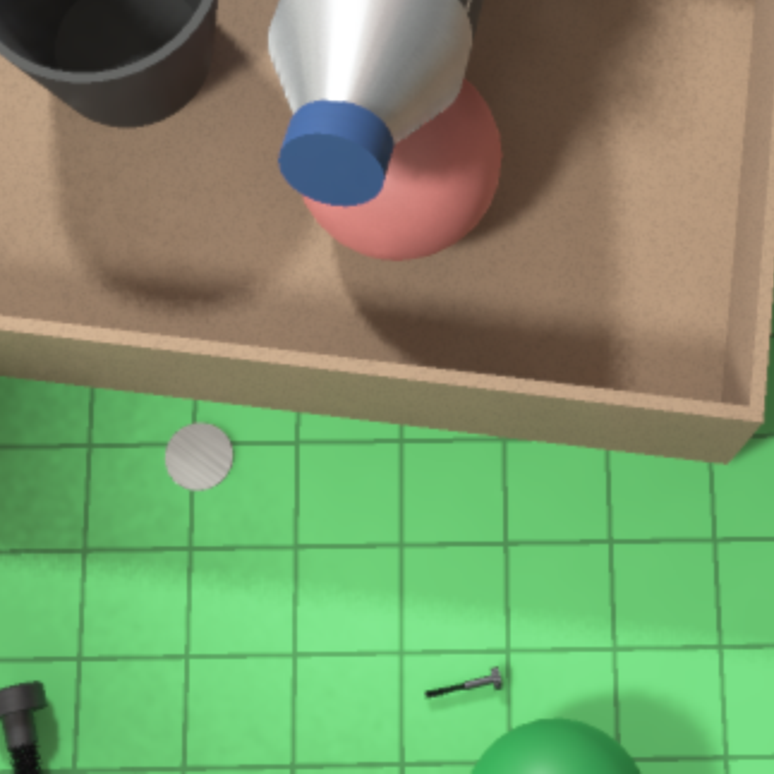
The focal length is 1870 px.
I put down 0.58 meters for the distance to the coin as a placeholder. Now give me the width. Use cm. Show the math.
Distance ≈ 60.8 cm
Endpoints: (166, 456), (233, 456)
Span in the image = 233 − 166 = 67 px
Real span = distance × span in the image / focal length = 60.8 × 67 / 1870 = 2.2 cm
